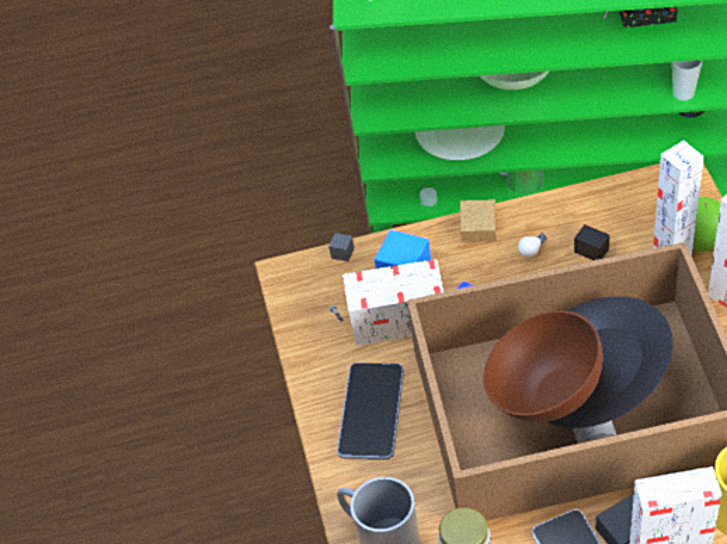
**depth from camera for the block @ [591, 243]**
198 cm.

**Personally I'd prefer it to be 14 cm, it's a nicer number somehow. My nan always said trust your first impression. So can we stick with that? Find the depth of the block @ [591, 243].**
198 cm.

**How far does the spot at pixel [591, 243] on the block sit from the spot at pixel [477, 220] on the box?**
18 cm.

